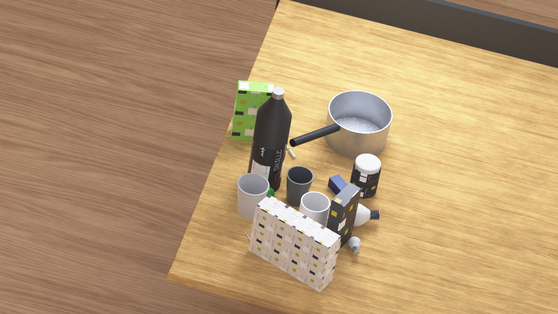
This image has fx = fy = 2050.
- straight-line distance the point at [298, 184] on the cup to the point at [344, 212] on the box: 0.19m.
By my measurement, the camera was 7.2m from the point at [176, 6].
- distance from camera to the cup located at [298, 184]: 5.18m.
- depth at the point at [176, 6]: 7.2m.
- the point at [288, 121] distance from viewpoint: 5.12m.
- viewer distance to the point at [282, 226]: 4.98m.
